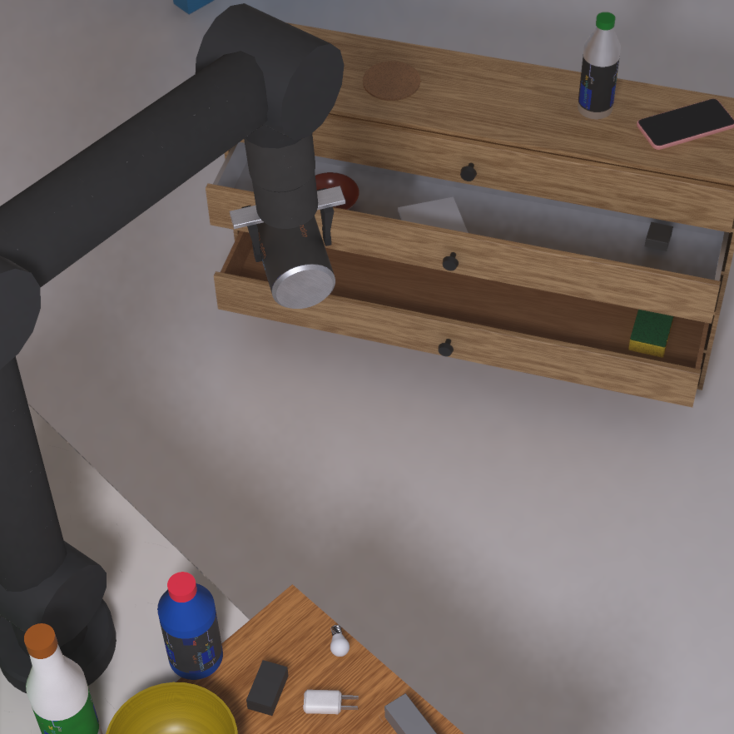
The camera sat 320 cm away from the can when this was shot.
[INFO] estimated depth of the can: 320 cm
